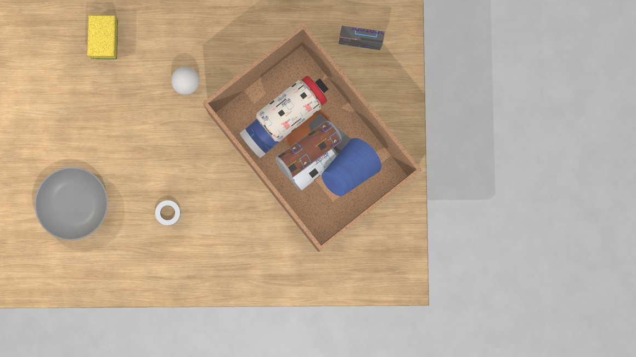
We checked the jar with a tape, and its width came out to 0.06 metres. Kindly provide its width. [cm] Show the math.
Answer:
Physical size: about 6.0 cm, as given
No estimate is needed, so the answer is 6.0 cm.
